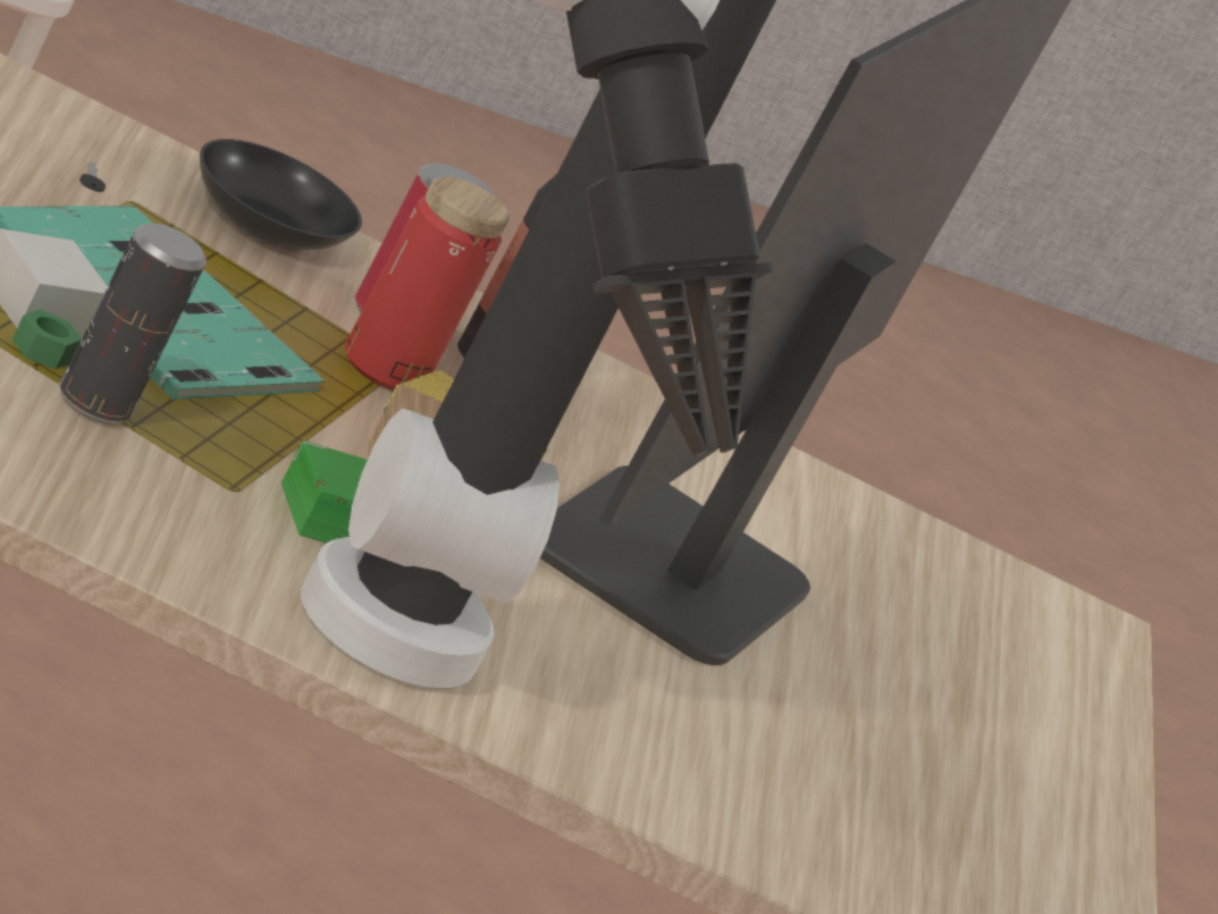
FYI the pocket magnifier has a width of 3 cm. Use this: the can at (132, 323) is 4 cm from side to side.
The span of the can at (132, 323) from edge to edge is 4 cm.
